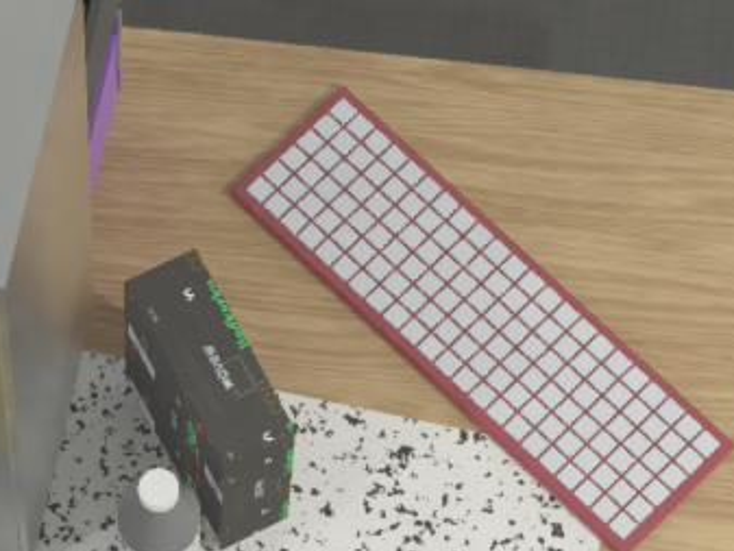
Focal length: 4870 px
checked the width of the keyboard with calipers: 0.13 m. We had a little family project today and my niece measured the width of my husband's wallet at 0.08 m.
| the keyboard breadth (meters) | 0.13 |
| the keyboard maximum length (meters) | 0.43 |
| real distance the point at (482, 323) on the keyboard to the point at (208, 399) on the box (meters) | 0.33 |
